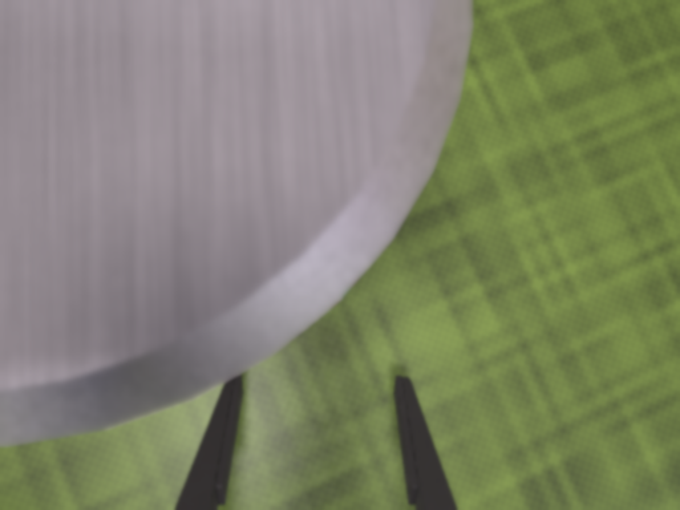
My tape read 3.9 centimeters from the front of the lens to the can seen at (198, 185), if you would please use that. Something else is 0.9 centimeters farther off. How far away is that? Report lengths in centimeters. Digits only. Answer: 4.8
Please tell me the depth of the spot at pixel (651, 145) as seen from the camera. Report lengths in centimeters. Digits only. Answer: 16.3
